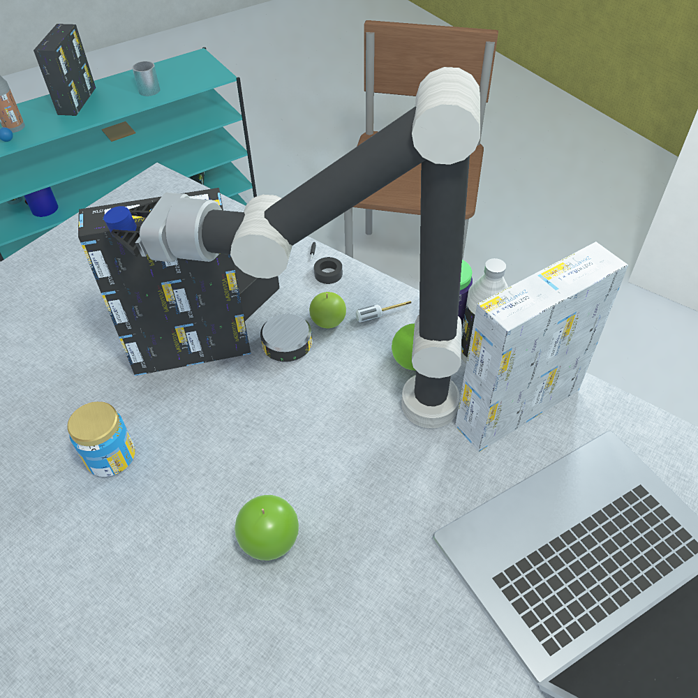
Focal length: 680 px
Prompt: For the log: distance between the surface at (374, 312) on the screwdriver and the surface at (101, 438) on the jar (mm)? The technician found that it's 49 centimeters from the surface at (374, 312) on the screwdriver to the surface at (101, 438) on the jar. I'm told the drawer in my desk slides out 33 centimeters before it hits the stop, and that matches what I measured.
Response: Straight line: 490mm.

